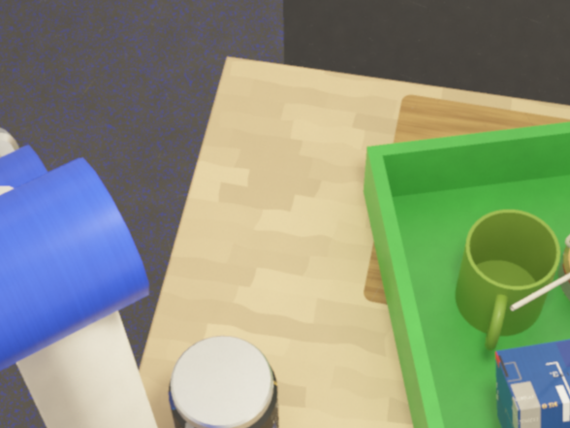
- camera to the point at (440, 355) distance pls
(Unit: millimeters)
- around 1081 millimetres
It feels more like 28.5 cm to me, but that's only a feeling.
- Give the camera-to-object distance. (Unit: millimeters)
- around 1081 millimetres
